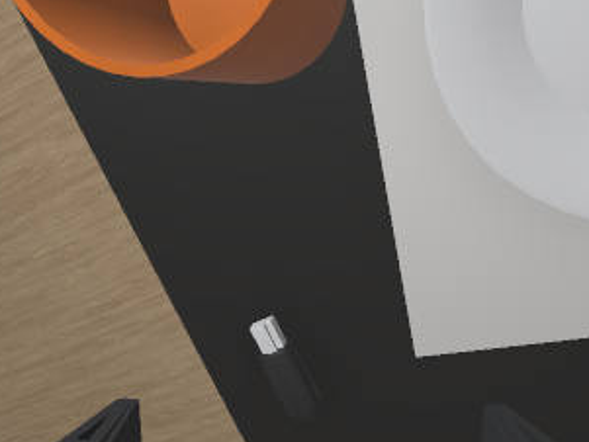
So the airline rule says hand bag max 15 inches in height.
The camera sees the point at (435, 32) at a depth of 8.2 inches.
